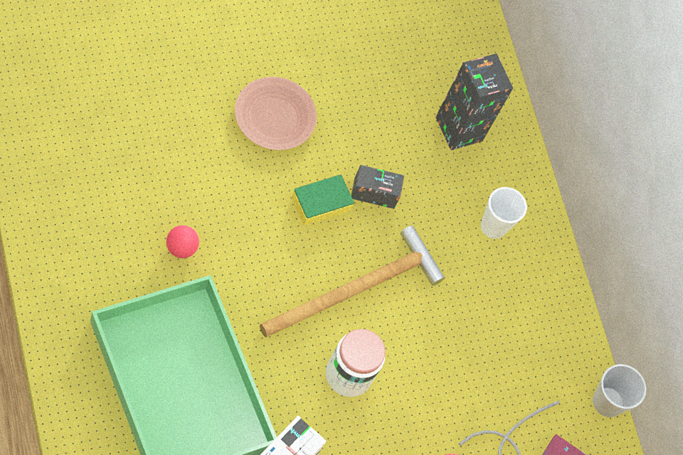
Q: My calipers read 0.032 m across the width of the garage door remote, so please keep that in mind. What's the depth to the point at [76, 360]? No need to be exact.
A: The camera is 2.9 m from the point at [76, 360].
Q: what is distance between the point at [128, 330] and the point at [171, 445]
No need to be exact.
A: It's about 0.2 m.
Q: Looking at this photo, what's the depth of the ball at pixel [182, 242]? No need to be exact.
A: 3 m.
